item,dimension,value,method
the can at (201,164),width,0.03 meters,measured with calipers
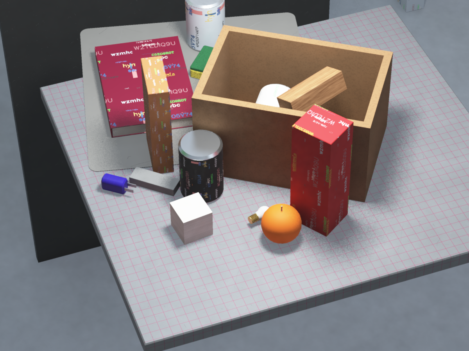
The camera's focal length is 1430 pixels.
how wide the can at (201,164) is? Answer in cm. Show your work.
Real span = 3.0 cm (as stated)
No estimate is needed, so the answer is 3.0 cm.
